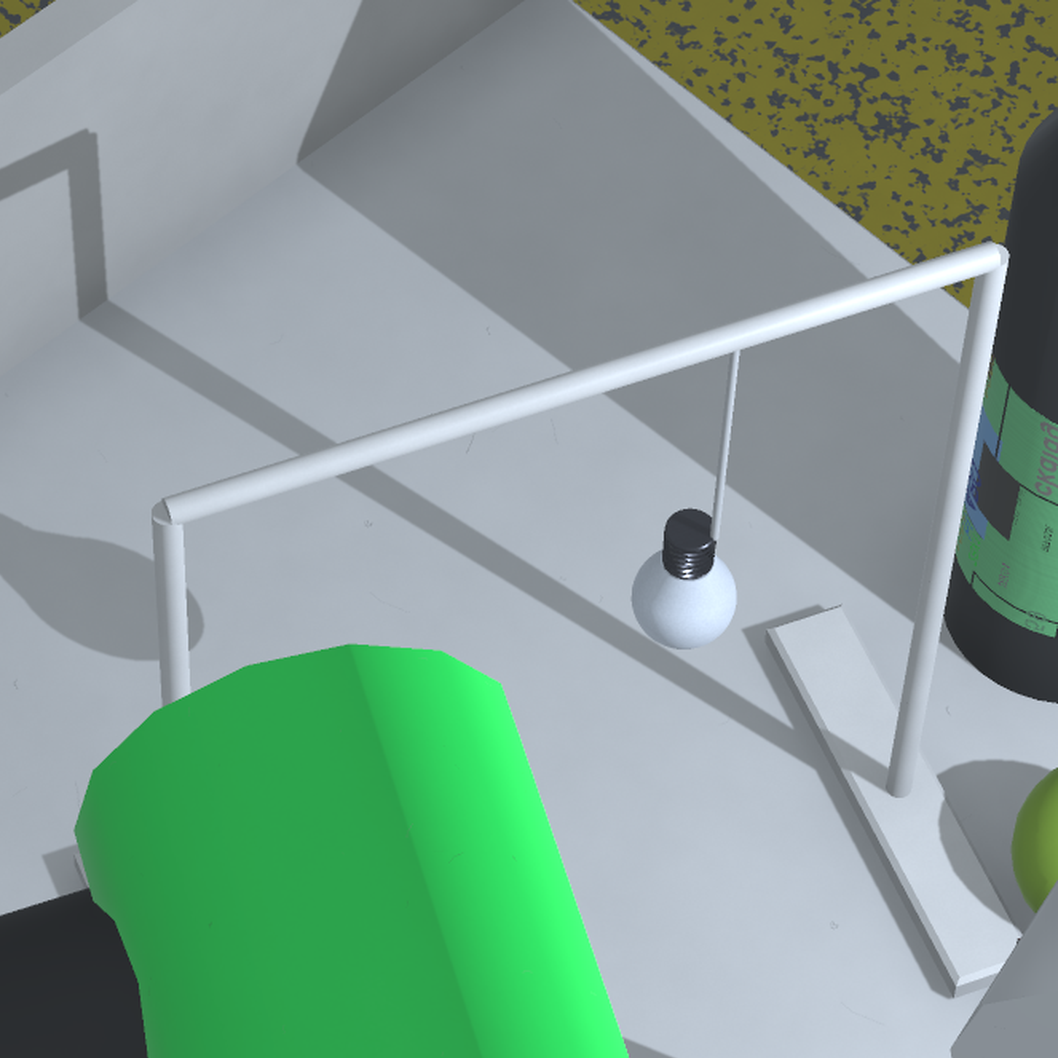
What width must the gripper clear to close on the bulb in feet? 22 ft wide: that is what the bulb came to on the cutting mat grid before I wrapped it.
I think there's been a mix-up: it looks like 0.1 ft, not 22 ft.
